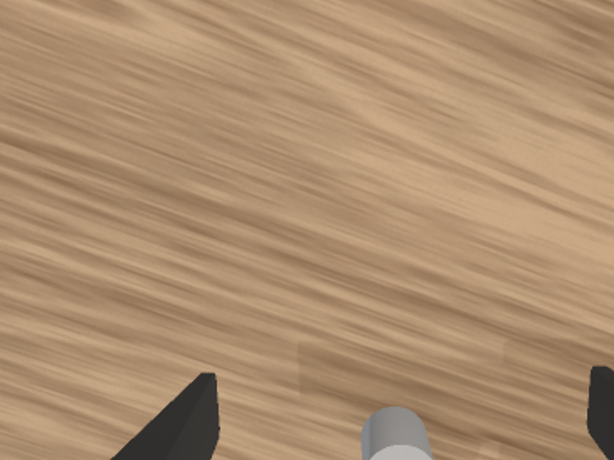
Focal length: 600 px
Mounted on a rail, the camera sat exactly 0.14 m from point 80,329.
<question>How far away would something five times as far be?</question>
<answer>0.7 m</answer>
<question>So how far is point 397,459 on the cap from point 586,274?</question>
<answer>0.06 m</answer>
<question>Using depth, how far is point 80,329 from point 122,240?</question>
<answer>0.02 m</answer>
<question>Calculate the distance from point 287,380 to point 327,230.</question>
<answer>0.04 m</answer>
